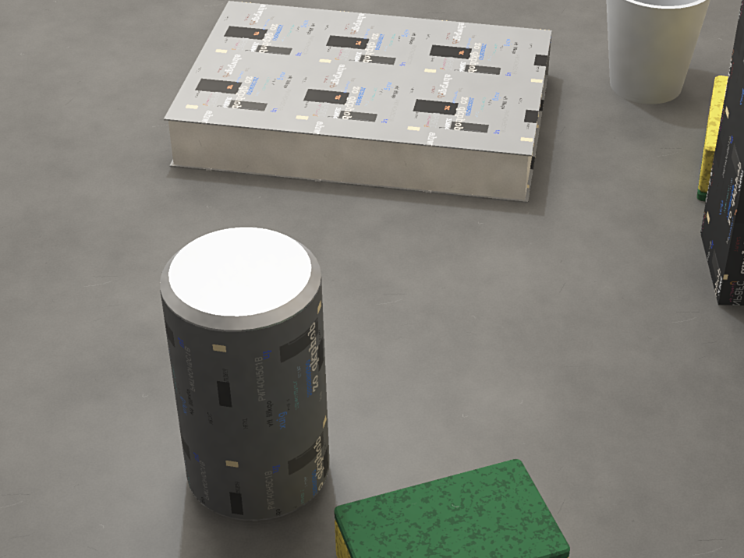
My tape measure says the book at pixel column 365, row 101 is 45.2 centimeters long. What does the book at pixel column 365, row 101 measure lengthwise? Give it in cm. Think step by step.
Real size = 45.2 cm (from the question)
So the length is 45.2 cm.
